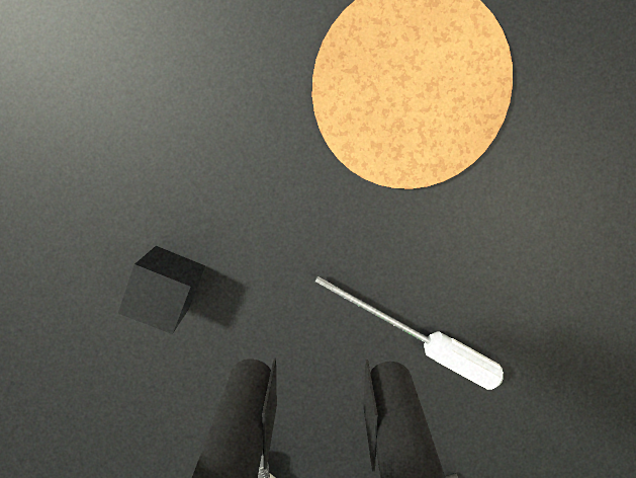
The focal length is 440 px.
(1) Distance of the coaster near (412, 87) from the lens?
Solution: Approx. 8.4 inches.
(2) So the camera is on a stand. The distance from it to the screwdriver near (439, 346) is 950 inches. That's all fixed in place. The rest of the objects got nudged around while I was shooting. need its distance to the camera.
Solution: I think there's been a mix-up: it looks like 9.6 inches, not 950 inches.
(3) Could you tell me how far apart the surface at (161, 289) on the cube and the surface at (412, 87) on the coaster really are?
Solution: Approx. 6.2 inches.
